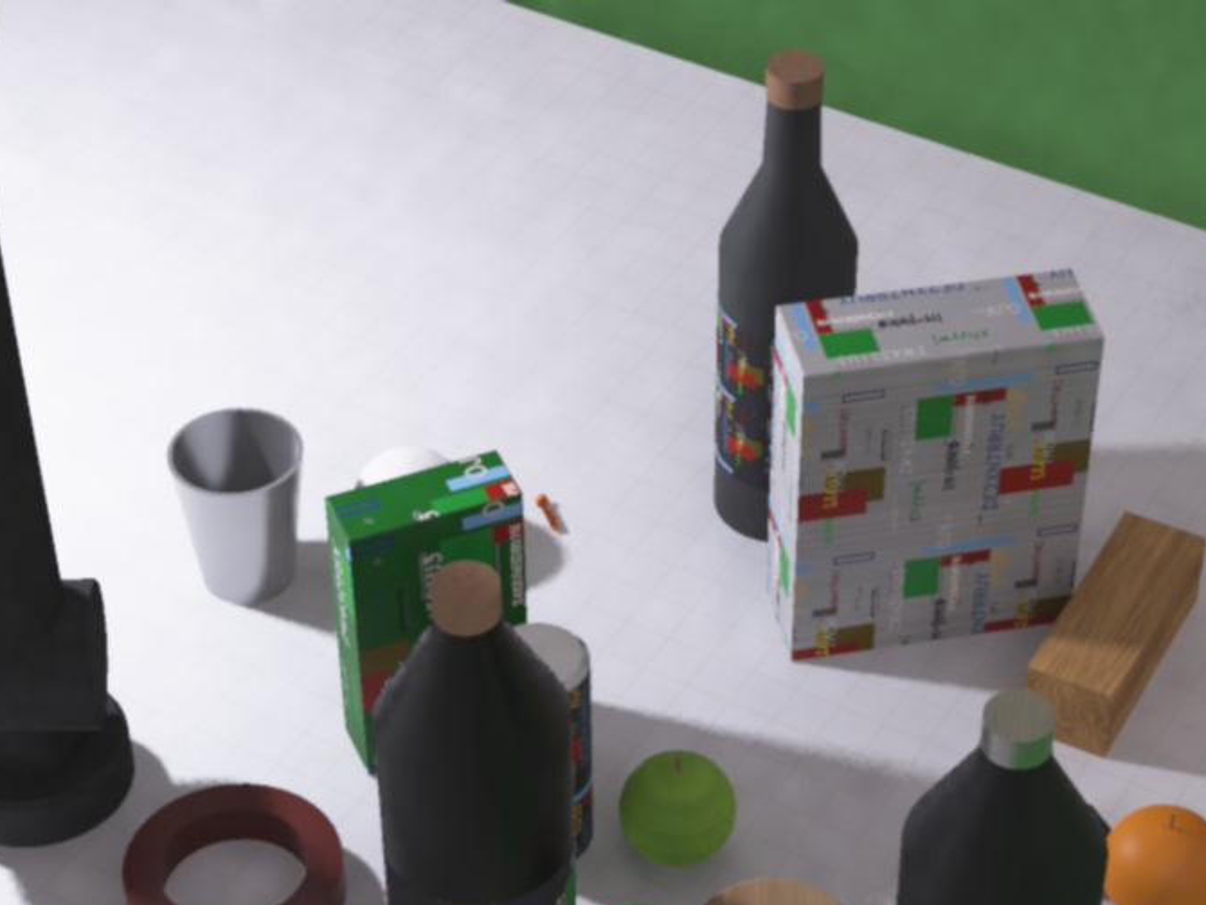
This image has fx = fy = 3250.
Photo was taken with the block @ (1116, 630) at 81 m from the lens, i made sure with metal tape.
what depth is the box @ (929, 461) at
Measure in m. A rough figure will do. Around 1.7 m
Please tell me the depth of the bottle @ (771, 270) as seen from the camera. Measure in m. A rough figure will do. Around 1.7 m
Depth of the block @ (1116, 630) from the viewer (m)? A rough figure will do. That 81 m doesn't fit this picture. I'd estimate 1.7 m.
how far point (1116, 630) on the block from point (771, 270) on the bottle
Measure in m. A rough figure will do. Around 0.3 m
